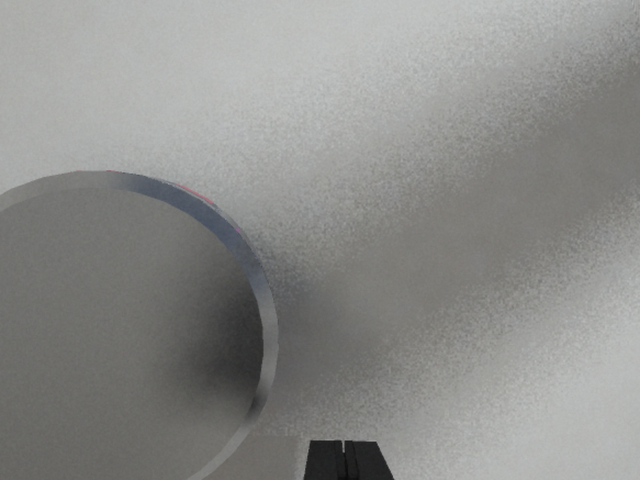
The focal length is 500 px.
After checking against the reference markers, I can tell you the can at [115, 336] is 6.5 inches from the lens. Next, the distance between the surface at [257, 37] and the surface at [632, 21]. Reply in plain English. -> It comes to 7 inches.
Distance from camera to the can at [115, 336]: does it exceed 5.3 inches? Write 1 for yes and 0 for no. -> 1
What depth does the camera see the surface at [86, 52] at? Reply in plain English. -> 7.9 inches from the camera.
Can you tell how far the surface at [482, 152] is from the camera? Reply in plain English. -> That's 9 inches.
